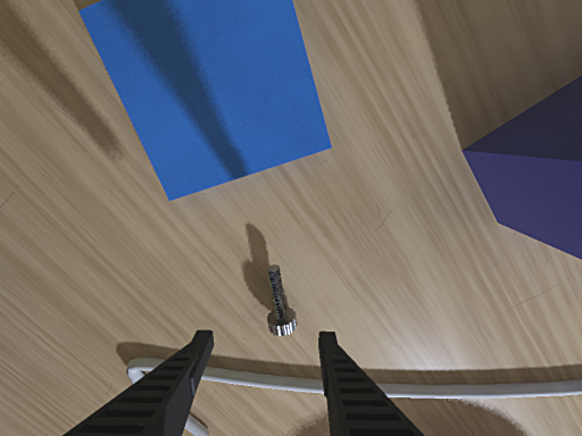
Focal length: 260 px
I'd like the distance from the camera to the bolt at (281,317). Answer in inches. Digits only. 4.8
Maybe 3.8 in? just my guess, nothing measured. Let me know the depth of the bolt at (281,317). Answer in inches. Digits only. 4.8
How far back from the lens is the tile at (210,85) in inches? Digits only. 3.8
